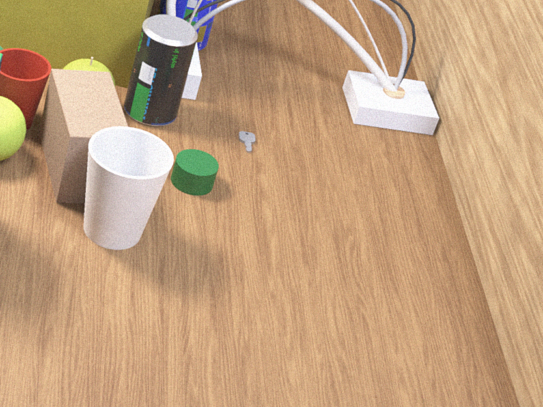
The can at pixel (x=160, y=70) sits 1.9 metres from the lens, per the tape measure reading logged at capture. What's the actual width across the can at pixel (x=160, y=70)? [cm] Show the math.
Depth ≈ 190.0 cm (from the question)
Opposite edges: (133, 64), (186, 77)
Apparent span = √((186 − 133)² + (77 − 64)²) = 55 px
Focal length ≈ 1280 px
Physical span = depth × apparent span / focal length = 190.0 × 55 / 1280 = 8.2 cm
